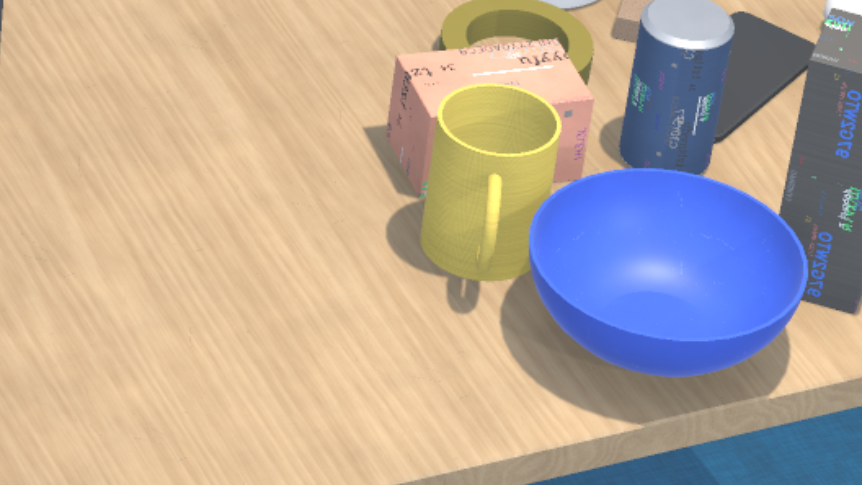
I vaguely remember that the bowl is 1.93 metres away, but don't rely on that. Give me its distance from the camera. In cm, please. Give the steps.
True size ≈ 19.2 cm
Edge pixels: (533, 272), (807, 272)
Apparent size = 807 - 533 = 274 px
Focal length ≈ 4290 px
Depth = focal length · true size / apparent size = 4290 · 19.2 / 274 = 300.6 cm
